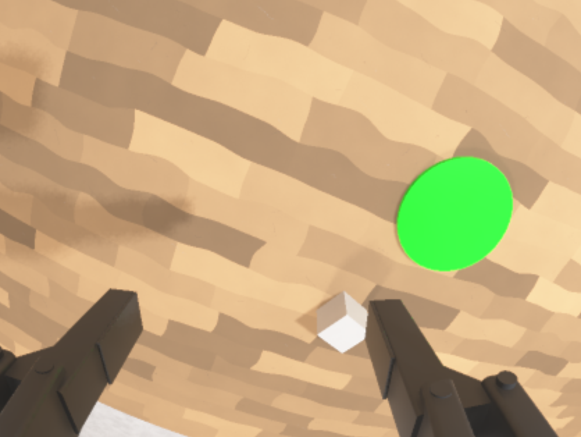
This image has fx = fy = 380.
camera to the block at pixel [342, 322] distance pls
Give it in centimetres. 26.2 centimetres.
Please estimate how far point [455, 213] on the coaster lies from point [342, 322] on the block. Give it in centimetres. 11 centimetres.
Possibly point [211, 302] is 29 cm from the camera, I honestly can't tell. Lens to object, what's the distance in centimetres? 29.4 centimetres.
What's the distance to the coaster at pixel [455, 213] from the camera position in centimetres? 24.7 centimetres.
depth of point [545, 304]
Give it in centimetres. 29.1 centimetres.
